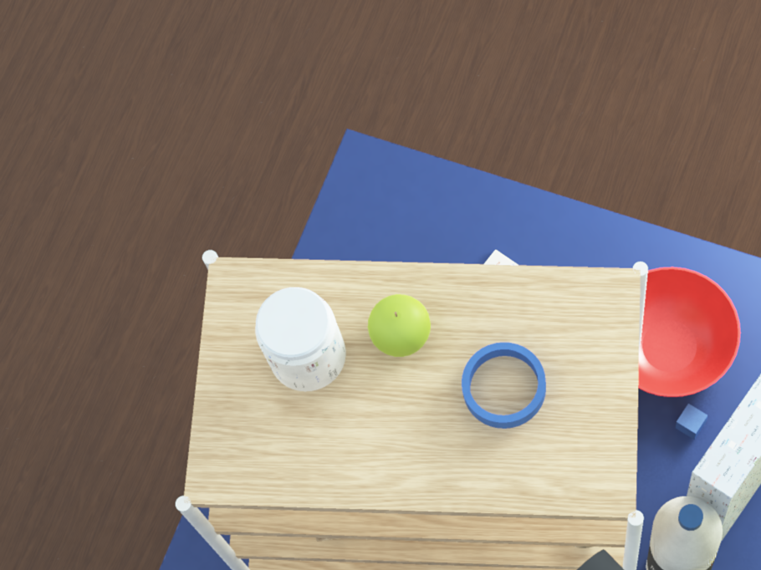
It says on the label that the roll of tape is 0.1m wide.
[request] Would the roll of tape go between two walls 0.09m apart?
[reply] nope
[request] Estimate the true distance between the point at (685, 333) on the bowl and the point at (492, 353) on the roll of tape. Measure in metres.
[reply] 0.71m
